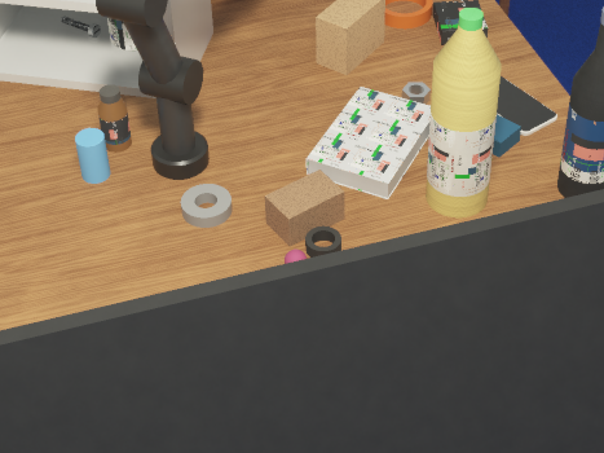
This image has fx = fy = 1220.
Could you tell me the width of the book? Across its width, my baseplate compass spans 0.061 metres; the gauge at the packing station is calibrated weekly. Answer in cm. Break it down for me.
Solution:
Depth ≈ 179.9 cm
Edge pixels: (330, 127), (415, 155)
Size in pixels = √((415 - 330)² + (155 - 127)²) = 89 px
Physical size = depth × size in pixels / focal length = 179.9 × 89 / 1220 = 13.1 cm
